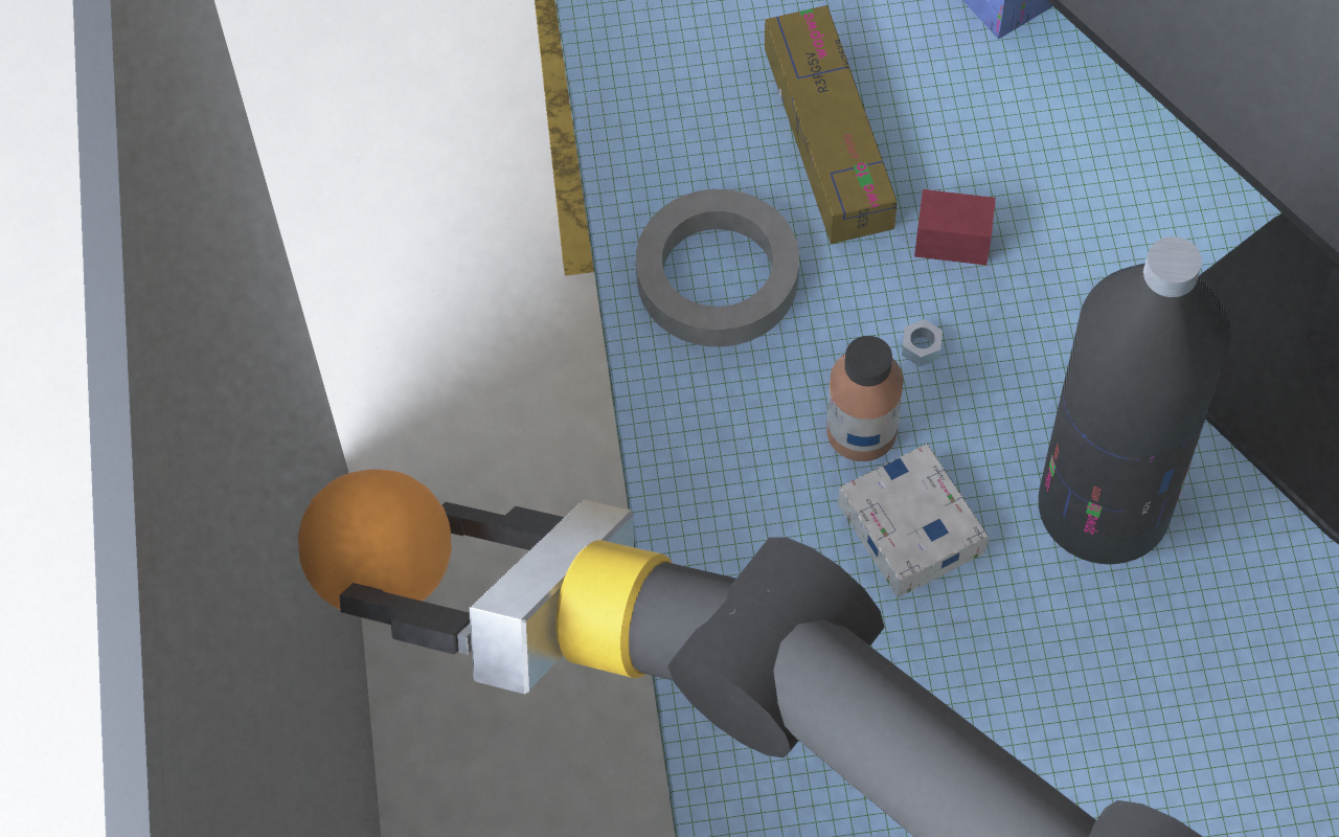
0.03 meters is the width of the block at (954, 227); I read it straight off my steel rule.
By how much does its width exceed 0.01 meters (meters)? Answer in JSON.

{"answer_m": 0.02}

